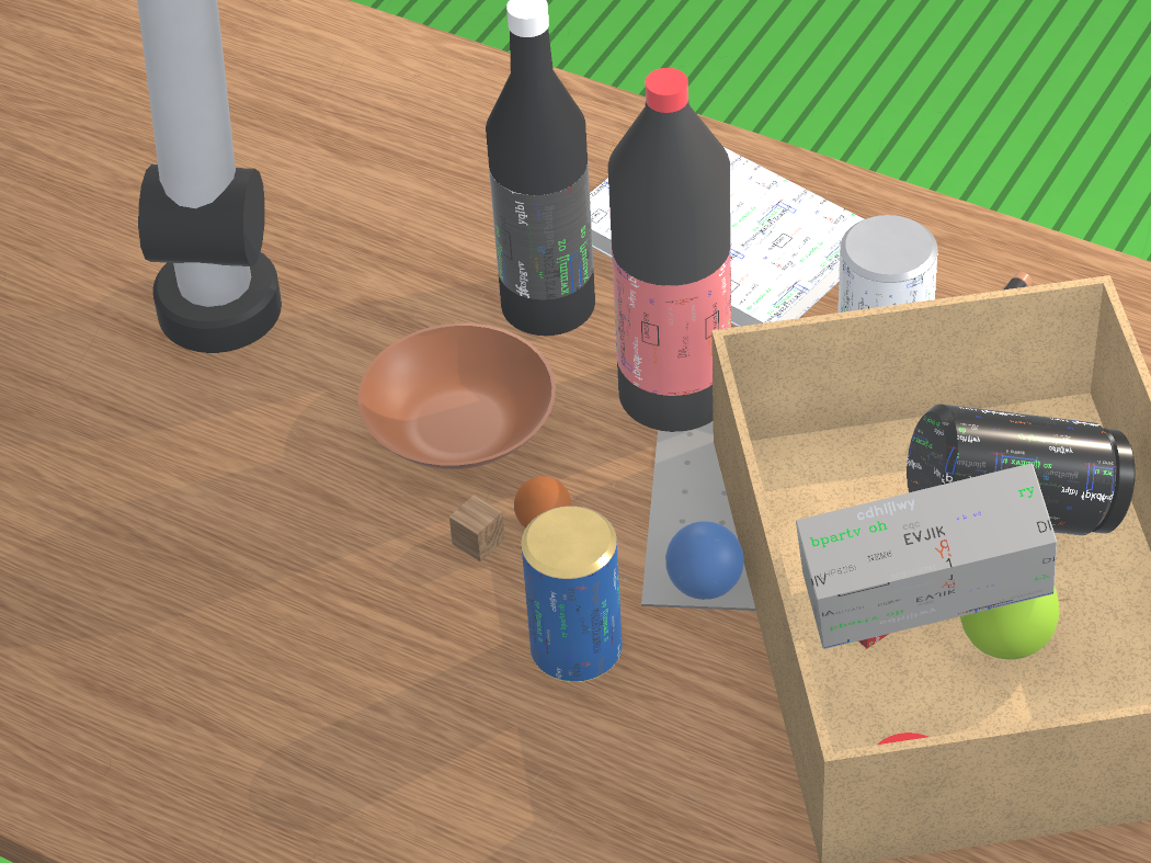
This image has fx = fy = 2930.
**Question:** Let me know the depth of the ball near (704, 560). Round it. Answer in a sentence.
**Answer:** It's roughly 209 centimetres from the lens.

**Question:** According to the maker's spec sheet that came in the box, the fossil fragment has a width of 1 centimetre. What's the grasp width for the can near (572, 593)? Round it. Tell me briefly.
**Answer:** Probably around 6 centimetres.

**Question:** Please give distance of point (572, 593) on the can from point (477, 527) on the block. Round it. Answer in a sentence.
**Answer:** The distance is about 16 centimetres.

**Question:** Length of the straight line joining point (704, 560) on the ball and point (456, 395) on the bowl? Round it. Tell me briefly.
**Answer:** About 29 centimetres, straight-line.

